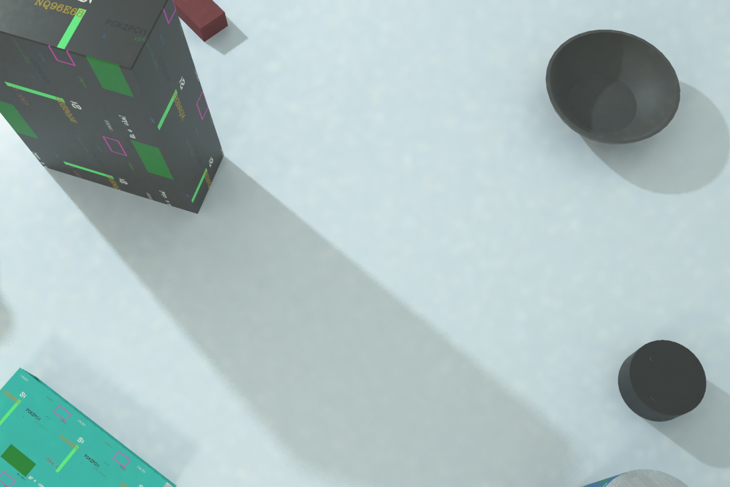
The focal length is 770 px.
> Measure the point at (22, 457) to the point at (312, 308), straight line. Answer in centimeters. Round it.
24
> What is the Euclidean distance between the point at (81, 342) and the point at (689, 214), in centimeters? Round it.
52
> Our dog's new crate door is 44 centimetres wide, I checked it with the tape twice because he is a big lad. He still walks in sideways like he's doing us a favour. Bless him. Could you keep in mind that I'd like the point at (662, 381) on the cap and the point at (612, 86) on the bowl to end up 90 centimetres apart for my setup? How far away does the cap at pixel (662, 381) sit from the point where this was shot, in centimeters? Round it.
58
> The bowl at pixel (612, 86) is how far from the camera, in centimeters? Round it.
71
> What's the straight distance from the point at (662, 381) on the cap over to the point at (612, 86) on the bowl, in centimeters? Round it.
28
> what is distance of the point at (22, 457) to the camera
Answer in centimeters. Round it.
55
